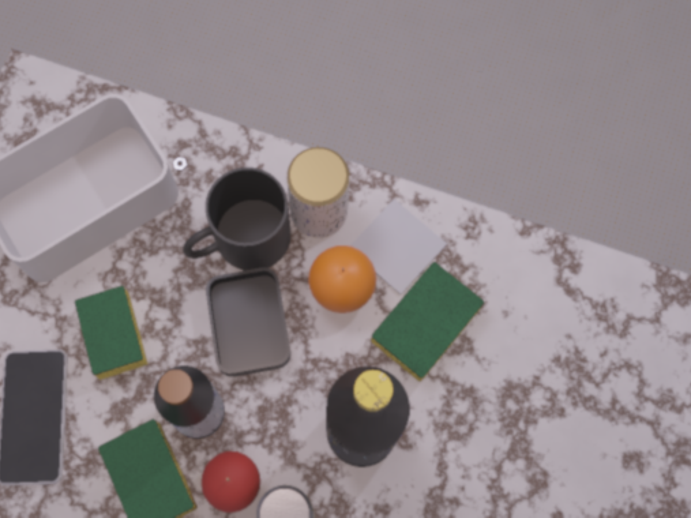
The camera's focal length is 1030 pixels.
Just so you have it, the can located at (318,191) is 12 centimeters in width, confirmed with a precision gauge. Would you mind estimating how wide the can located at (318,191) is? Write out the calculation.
Physical size: about 12.0 cm (given)
There's nothing to calculate: the width is 12.0 cm.
